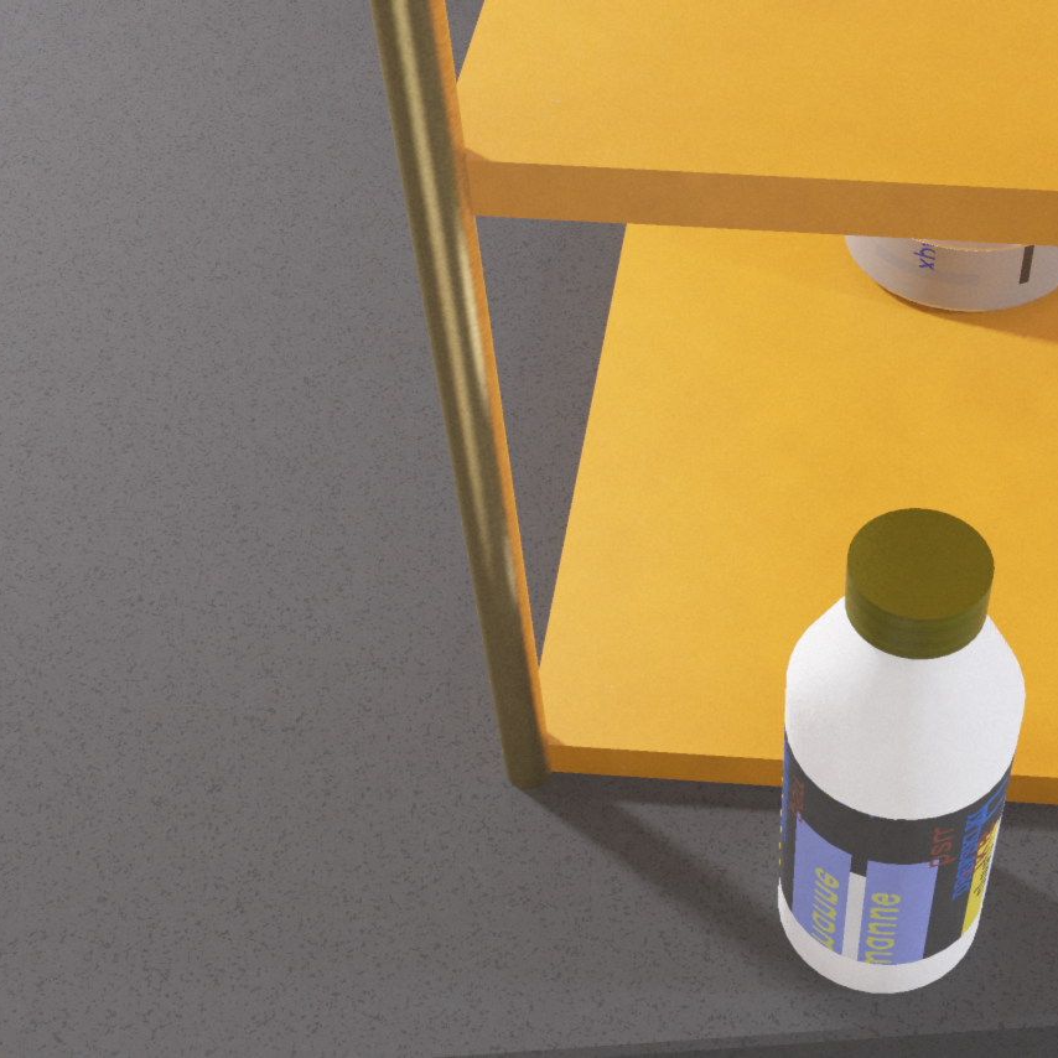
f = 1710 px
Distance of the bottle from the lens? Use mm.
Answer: 358mm
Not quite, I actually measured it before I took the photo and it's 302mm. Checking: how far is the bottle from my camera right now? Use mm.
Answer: 302mm
